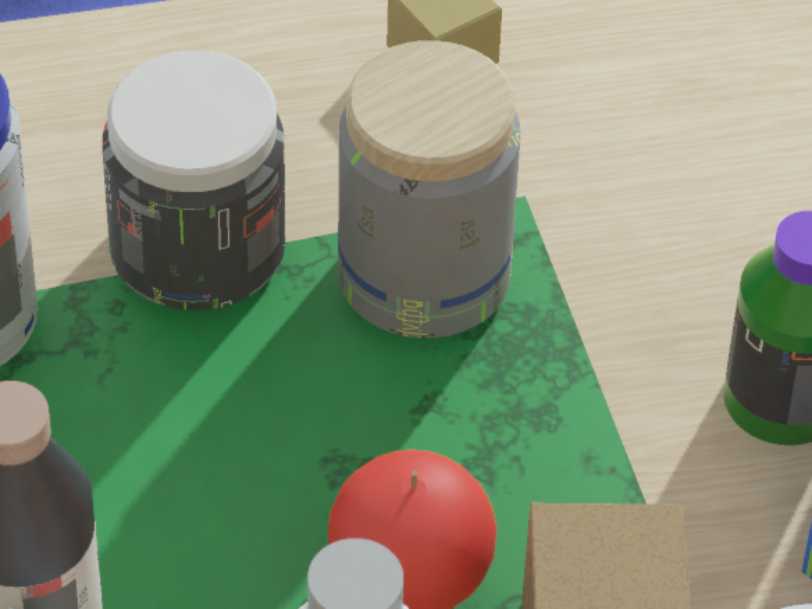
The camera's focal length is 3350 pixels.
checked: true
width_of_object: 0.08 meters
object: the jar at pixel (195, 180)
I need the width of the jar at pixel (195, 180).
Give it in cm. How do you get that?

Physical size ≈ 8.0 cm (given)
There's nothing to calculate: the width is 8.0 cm.
